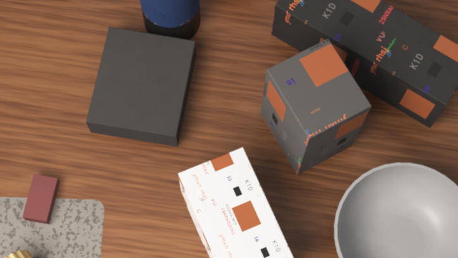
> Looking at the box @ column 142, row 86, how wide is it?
The box @ column 142, row 86 measures 9.2 centimetres across.
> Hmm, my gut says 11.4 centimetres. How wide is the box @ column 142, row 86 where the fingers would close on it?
The width across the box @ column 142, row 86 works out to 9.2 centimetres.
